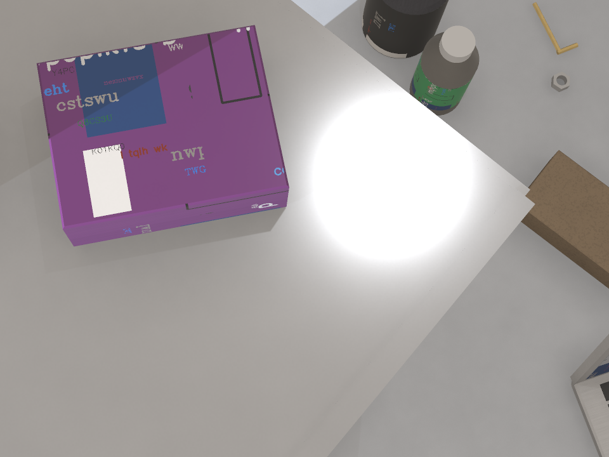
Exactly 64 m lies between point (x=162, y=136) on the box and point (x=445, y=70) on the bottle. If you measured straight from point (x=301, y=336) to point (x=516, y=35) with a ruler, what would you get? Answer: 78 centimeters.
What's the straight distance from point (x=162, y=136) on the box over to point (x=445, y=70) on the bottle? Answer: That 64 m doesn't fit this picture. I'd estimate 64 centimeters.
